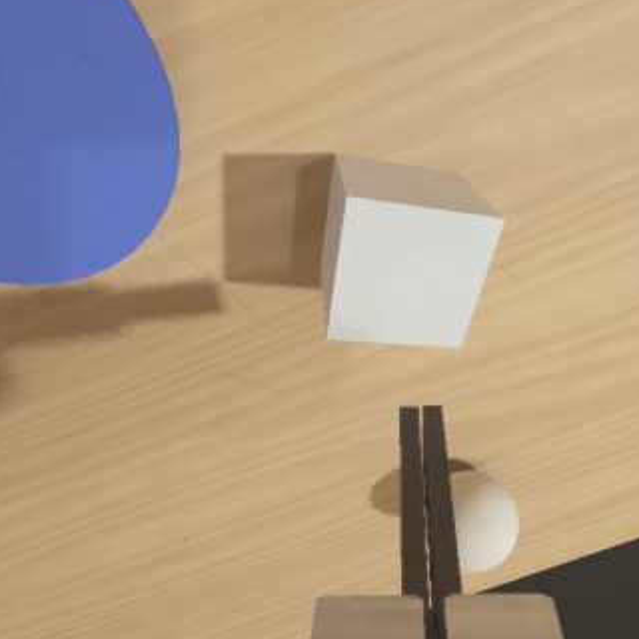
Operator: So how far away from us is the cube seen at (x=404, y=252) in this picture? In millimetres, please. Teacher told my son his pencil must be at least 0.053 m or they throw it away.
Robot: 100
